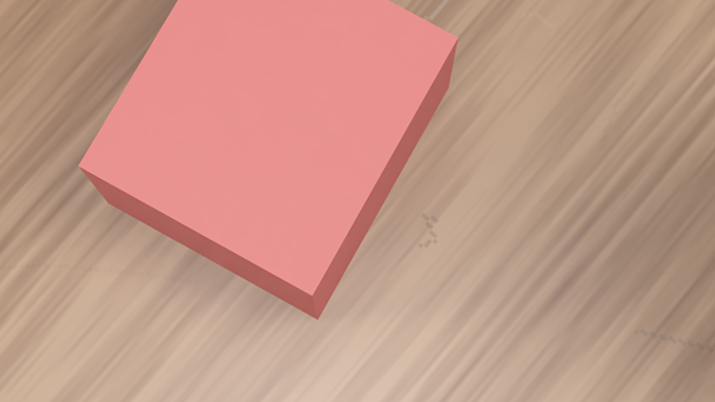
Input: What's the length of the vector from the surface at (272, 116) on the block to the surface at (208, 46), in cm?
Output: 1.4
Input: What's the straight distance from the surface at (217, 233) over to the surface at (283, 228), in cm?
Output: 1
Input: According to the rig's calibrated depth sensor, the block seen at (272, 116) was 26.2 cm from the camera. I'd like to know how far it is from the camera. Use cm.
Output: 26.2
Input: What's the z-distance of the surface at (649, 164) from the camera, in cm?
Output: 29.2
